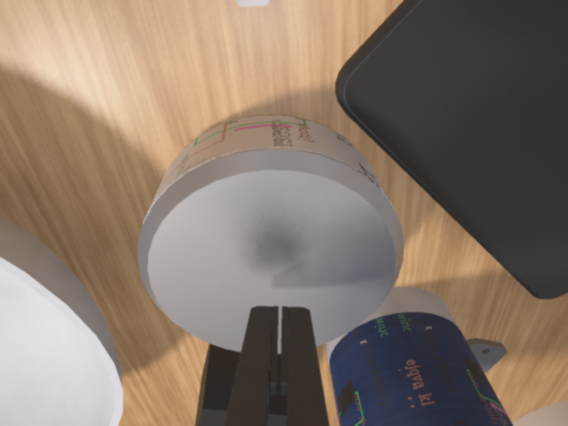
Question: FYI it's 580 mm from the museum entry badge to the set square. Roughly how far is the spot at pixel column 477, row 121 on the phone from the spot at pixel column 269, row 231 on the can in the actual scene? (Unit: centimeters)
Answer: In the real scene, the spot at pixel column 477, row 121 on the phone and the spot at pixel column 269, row 231 on the can are separated by 7.6 cm, point to point.

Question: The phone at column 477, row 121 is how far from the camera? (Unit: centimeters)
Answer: The depth of the phone at column 477, row 121 is 11.9 cm.

